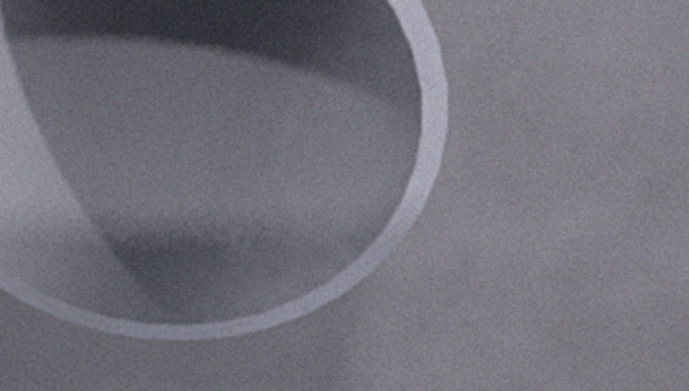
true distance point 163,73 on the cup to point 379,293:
4.7 inches.
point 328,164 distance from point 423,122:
1.3 inches.
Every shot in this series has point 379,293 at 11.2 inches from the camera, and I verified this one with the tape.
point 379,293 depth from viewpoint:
11.2 inches.
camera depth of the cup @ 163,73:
7.3 inches.
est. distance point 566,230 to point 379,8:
5.7 inches.
